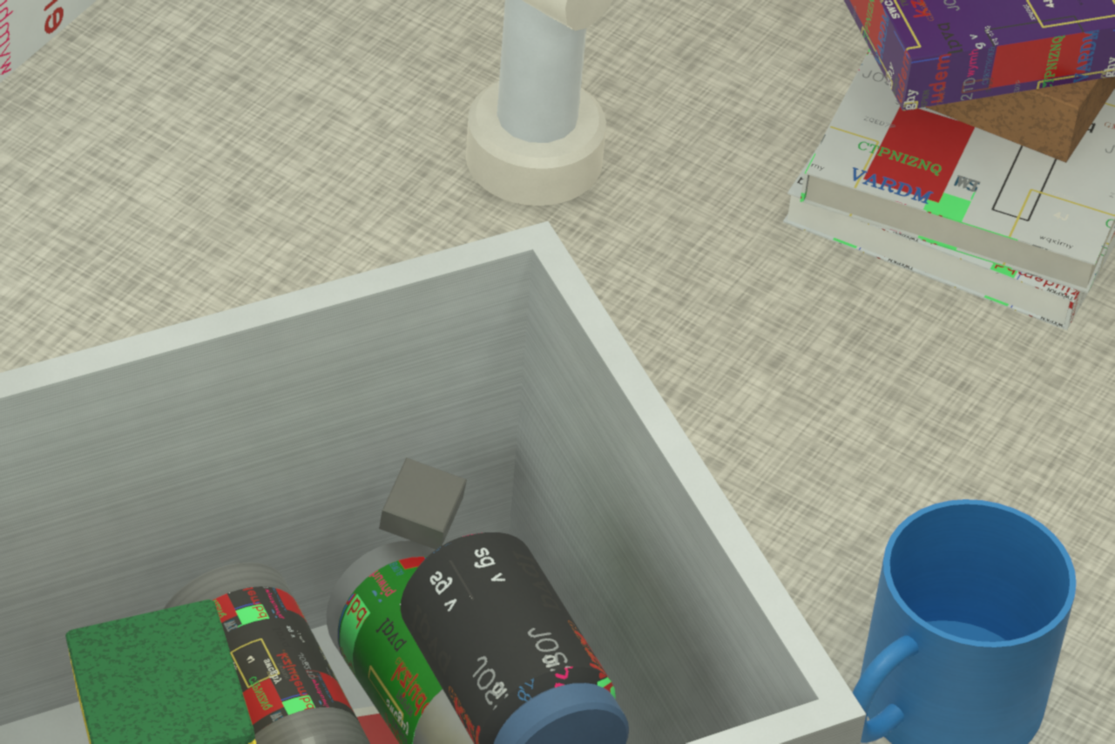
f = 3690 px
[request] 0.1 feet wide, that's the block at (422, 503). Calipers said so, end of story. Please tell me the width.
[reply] 0.1 feet
